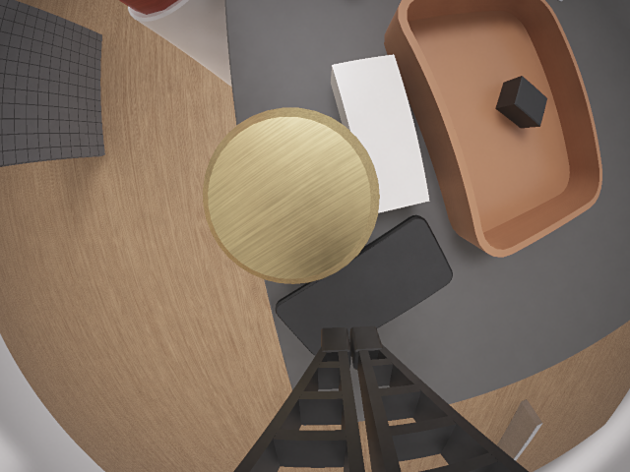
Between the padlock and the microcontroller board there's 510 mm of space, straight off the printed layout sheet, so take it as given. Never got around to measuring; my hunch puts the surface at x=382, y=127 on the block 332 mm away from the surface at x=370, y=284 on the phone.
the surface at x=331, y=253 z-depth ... 96 mm
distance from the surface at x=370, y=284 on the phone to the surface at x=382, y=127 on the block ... 128 mm
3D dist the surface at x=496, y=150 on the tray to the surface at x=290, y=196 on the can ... 205 mm
